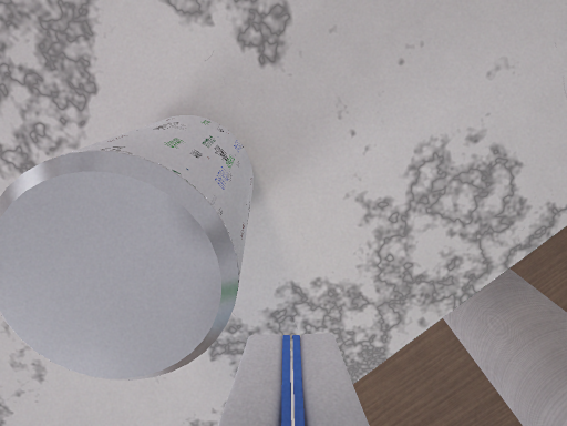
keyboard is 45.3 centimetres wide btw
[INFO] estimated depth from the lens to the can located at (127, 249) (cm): 10.1
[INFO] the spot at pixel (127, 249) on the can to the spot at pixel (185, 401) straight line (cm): 20
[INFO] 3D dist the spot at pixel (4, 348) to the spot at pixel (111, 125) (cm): 15.5
